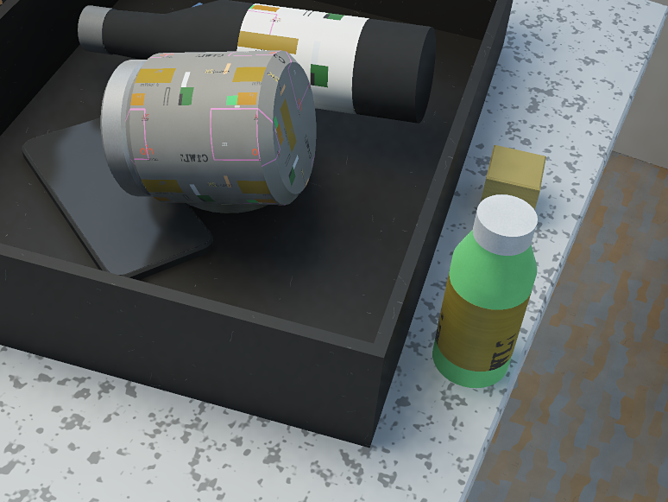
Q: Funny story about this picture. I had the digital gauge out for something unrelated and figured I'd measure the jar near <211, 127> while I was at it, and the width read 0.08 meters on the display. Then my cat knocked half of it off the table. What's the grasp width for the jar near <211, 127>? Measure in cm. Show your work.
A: True size ≈ 8.0 cm (given)
Answer: 8.0 cm
